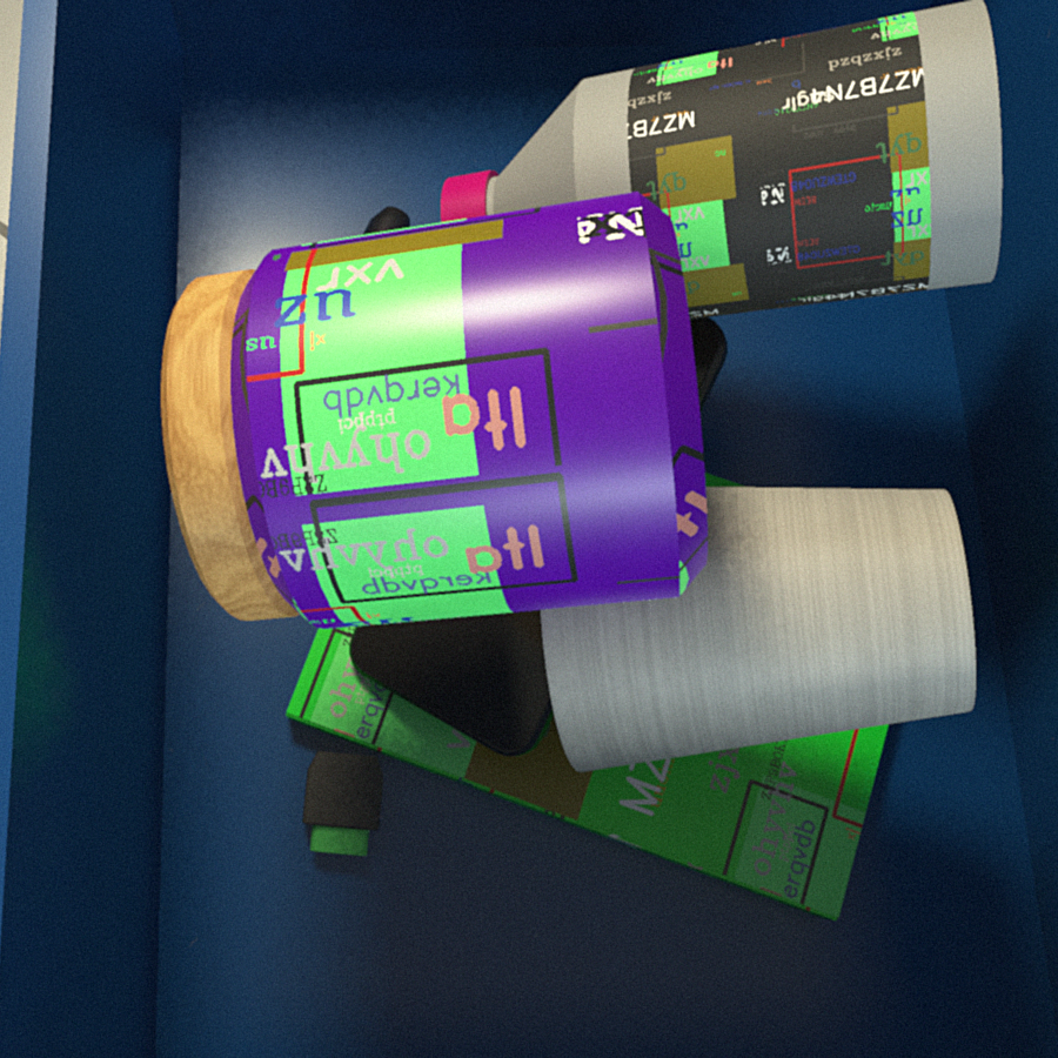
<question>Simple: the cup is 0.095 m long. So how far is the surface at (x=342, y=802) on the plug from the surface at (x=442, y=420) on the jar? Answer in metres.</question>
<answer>Roughly 0.198 m.</answer>
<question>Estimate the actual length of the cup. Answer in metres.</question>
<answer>0.095 m.</answer>
